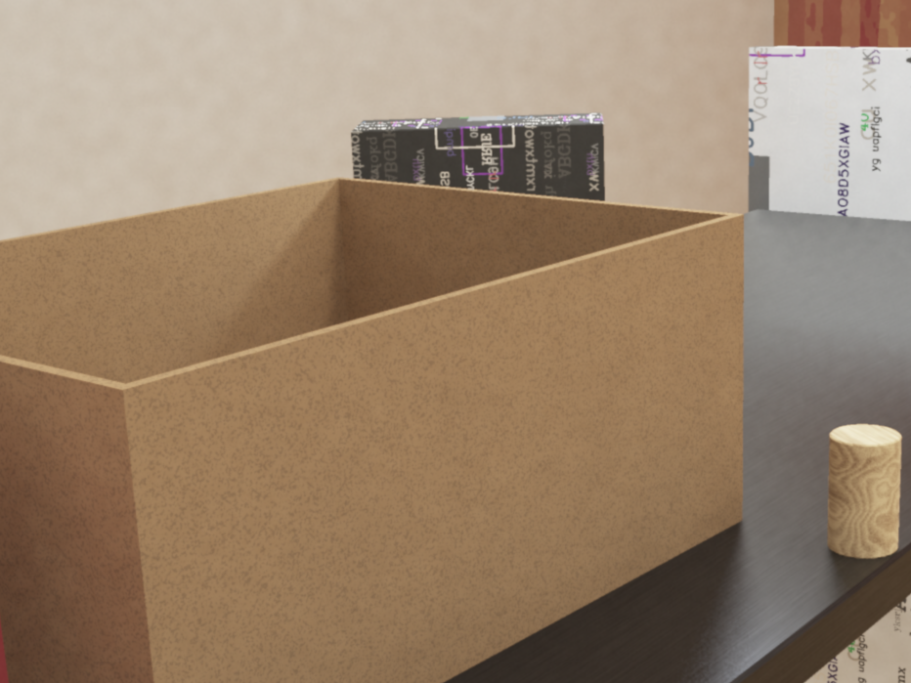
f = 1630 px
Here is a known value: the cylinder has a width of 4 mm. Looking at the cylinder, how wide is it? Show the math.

4 mm can't be right, so I'll go by the picture.
Distance ≈ 83.3 cm
Edges: (828, 491), (898, 492)
Size in pixels = sqrt((898 - 828)^2 + (492 - 491)^2) = 70 px
Real size = distance * size in pixels / focal length = 83.3 * 70 / 1630 = 3.6 cm
